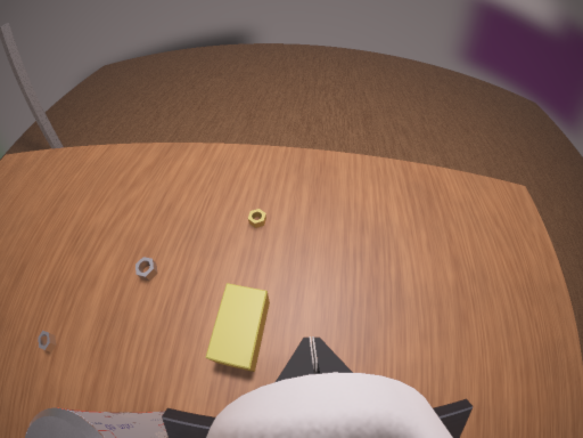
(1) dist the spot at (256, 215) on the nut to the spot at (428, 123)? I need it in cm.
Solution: ~247.7cm
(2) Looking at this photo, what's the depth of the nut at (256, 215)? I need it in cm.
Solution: ~26.3cm
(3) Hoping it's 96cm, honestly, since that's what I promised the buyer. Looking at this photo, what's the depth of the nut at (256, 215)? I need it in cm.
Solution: ~26.3cm
